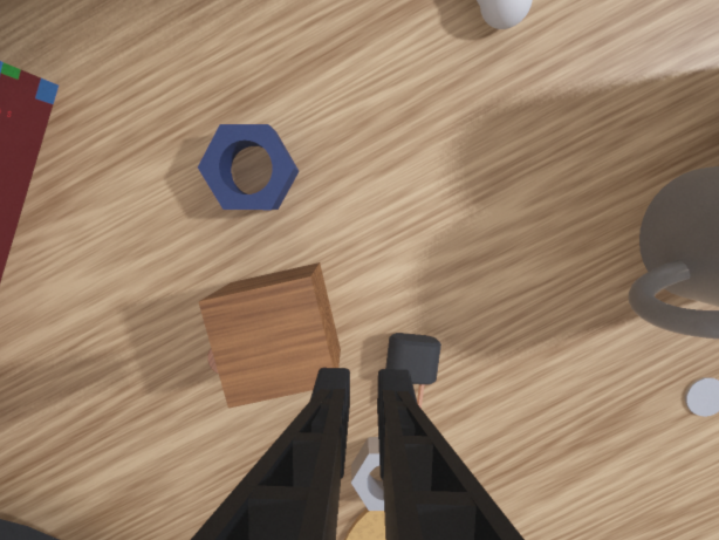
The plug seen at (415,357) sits 22 centimetres from the camera.
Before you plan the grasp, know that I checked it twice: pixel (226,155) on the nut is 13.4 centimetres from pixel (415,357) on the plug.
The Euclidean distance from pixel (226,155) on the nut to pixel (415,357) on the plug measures 13.4 centimetres.
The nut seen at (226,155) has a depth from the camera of 20.9 centimetres.
